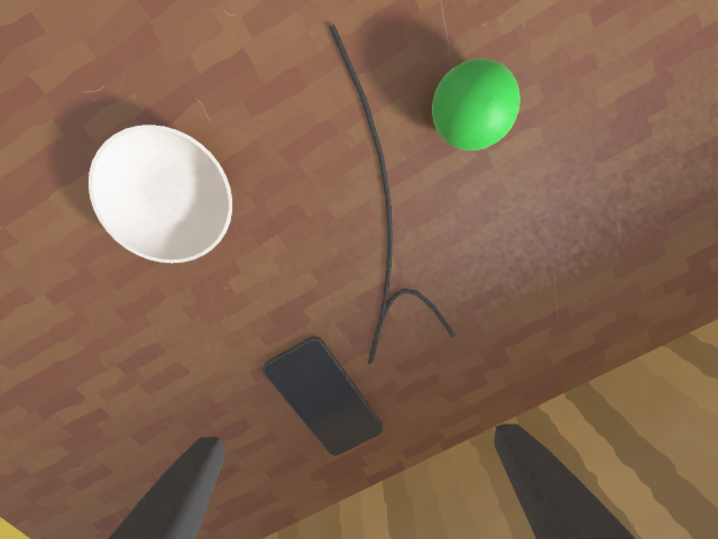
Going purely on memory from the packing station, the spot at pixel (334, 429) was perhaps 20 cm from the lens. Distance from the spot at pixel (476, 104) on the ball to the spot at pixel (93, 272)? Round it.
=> About 37 cm.
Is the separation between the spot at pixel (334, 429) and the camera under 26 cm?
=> No.
